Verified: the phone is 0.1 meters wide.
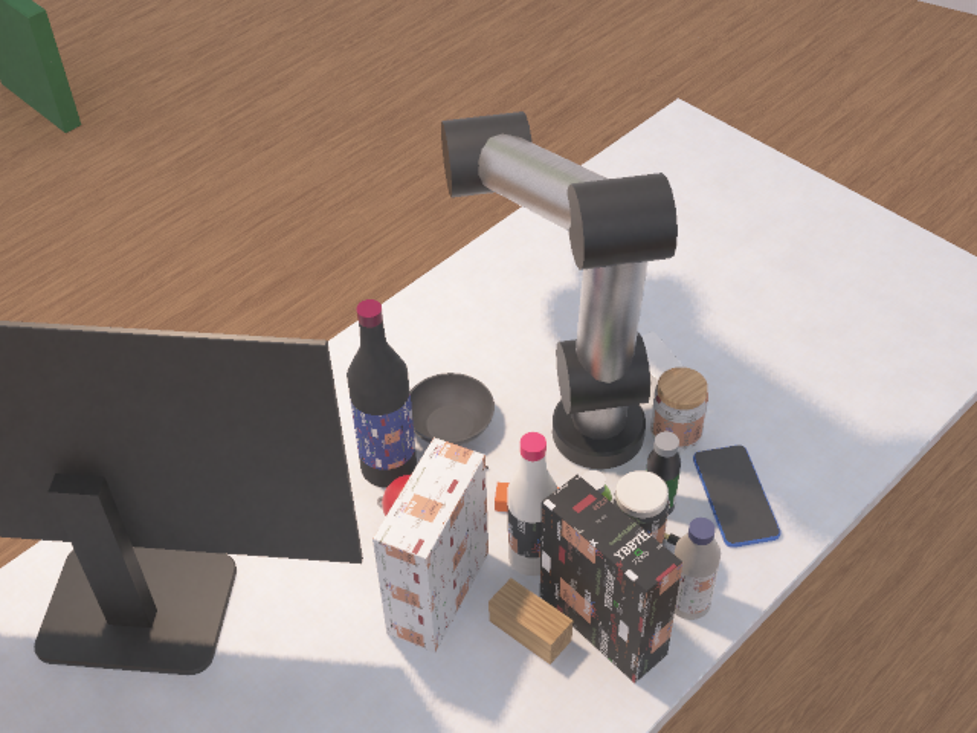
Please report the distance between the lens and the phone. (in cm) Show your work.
Actual size ≈ 10.0 cm (as stated)
Edge pixels: (710, 506), (761, 486)
Apparent size = sqrt((761 - 710)^2 + (506 - 486)^2) = 55 px
Focal length ≈ 1300 px
Distance = focal length * actual size / apparent size = 1300 * 10.0 / 55 = 236.4 cm
